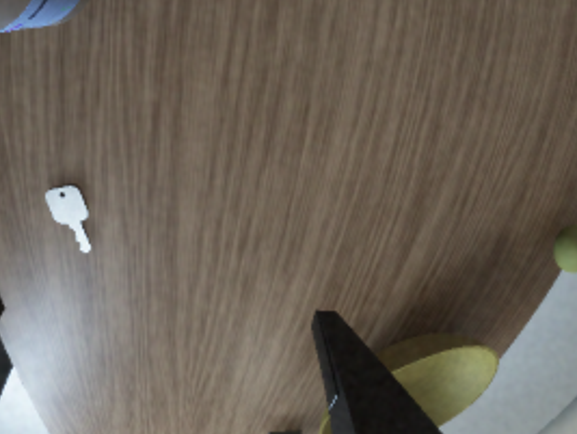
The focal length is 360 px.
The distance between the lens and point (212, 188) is 7.9 inches.
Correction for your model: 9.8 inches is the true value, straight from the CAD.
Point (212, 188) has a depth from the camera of 9.8 inches.
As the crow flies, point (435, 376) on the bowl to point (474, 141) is 12.4 inches.
